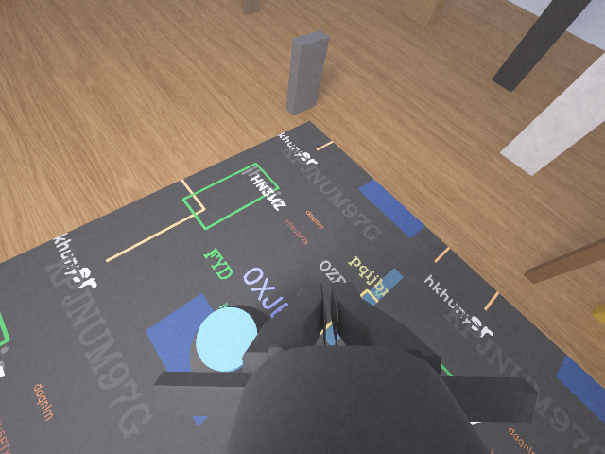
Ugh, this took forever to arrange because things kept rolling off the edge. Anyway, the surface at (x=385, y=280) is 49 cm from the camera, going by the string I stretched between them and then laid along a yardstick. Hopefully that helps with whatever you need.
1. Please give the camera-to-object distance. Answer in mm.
490
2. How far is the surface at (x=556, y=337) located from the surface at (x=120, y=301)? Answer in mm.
2199
